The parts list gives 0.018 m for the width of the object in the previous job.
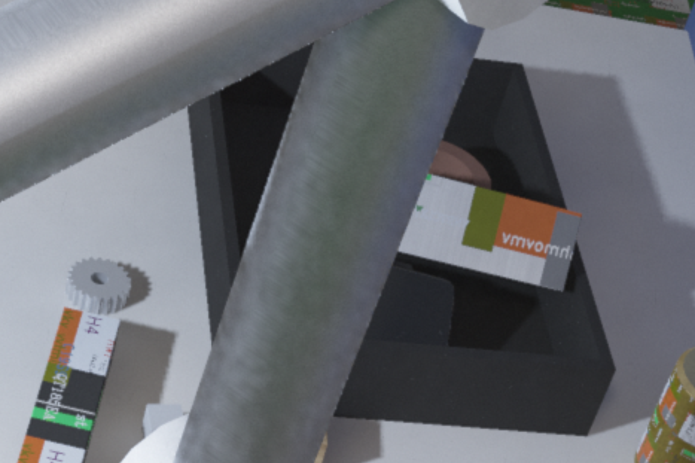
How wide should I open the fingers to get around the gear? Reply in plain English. Width-wise, the gear comes in at 0.05 m.
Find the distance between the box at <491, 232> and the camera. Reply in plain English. In camera coordinates, the box at <491, 232> has a depth of 1.64 m.
